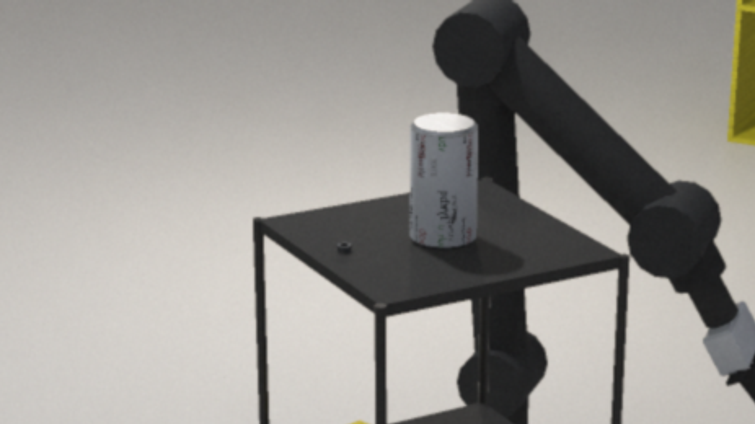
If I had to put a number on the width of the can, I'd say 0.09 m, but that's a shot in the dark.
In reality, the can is 0.06 m wide.
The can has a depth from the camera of 2 m.
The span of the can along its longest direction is 0.13 m.
